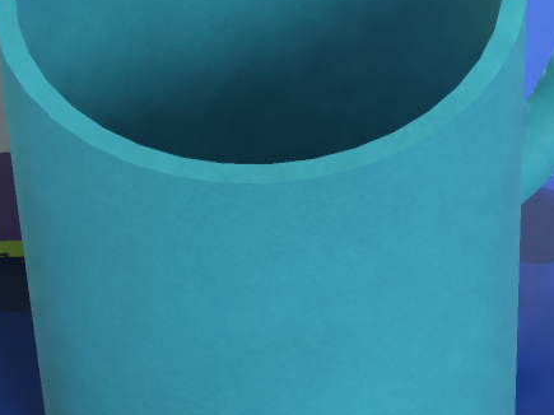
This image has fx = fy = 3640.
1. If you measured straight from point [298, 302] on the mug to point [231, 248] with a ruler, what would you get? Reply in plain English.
The distance is about 13 millimetres.
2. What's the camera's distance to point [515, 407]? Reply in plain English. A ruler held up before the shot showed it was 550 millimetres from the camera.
550 millimetres from the camera.
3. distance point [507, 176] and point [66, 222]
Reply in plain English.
60 millimetres
